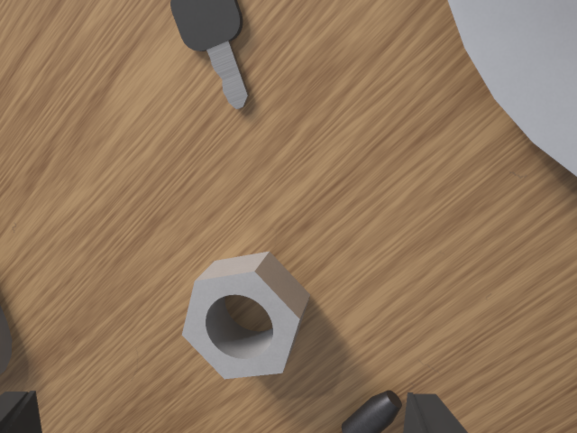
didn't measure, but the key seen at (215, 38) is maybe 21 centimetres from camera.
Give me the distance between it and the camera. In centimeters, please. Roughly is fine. 17 centimetres
